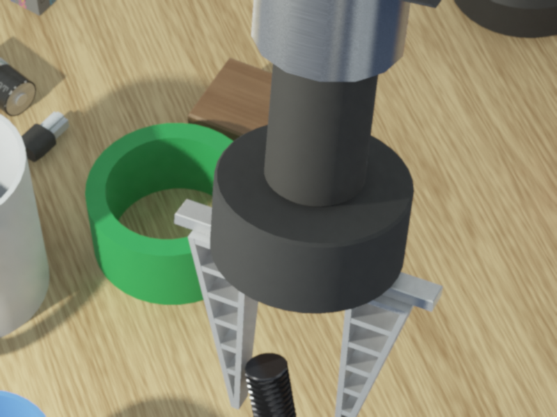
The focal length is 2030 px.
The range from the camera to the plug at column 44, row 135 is 125cm.
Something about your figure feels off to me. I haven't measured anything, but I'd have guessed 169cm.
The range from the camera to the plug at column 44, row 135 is 125cm.
